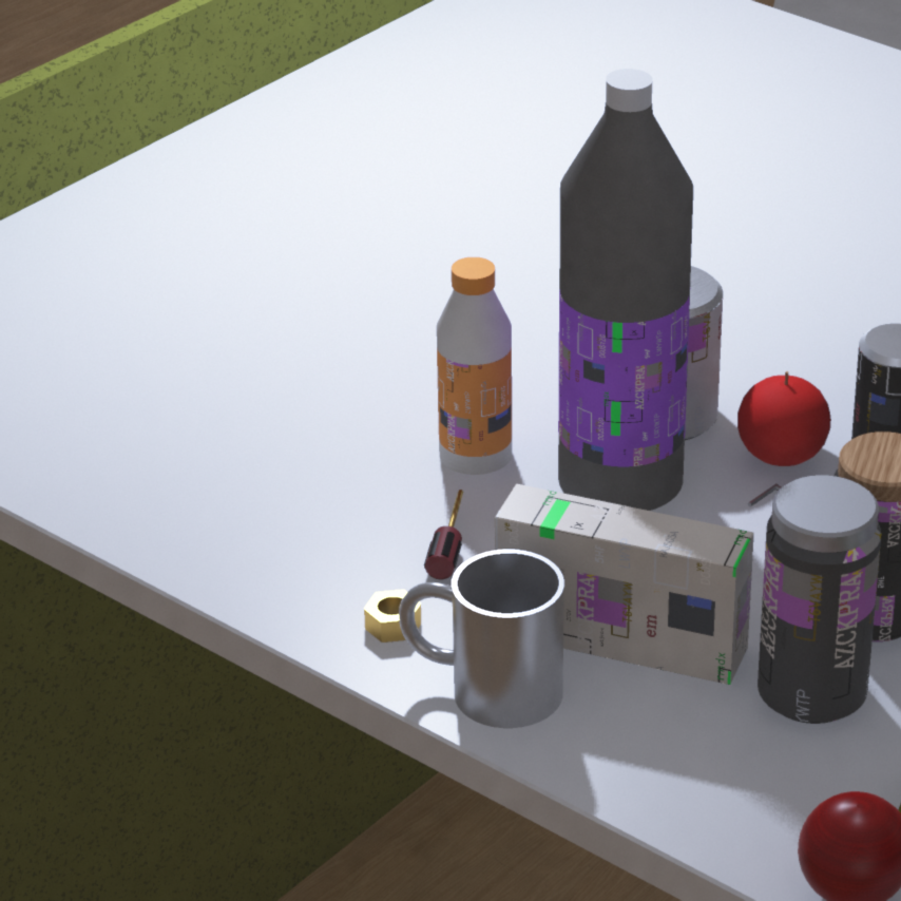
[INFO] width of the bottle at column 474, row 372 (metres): 0.05
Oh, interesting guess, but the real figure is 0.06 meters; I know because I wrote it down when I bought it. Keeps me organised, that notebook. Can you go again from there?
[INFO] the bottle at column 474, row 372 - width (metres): 0.06
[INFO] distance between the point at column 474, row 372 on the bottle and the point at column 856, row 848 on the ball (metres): 0.6
